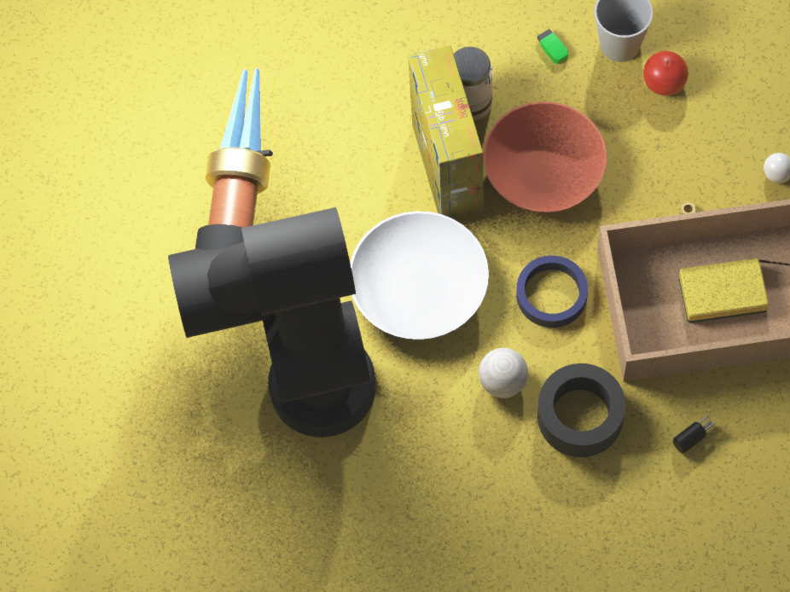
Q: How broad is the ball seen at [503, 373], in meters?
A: 0.06 m
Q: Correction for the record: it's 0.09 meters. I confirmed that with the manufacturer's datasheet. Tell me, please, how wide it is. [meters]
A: 0.09 m
